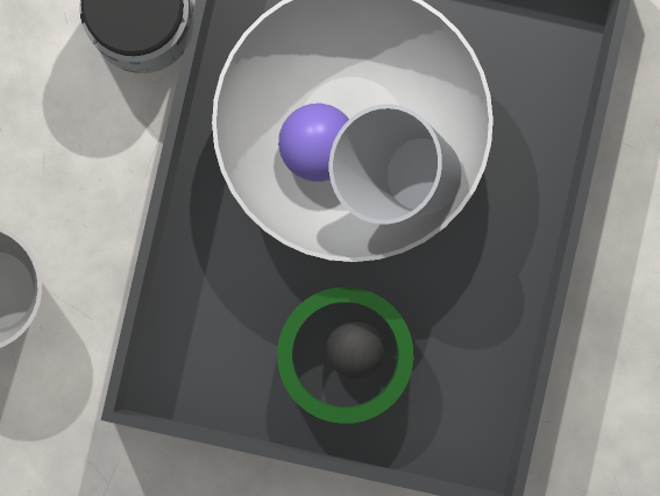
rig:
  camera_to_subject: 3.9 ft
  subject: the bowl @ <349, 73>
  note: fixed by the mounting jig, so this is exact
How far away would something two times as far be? 7.8 ft
